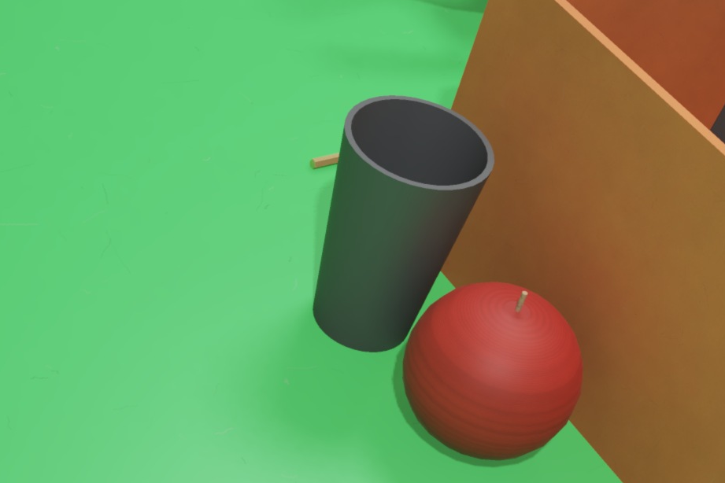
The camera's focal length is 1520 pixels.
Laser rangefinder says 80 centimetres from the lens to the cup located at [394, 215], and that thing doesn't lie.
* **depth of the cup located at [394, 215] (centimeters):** 80
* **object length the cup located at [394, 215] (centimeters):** 14.6
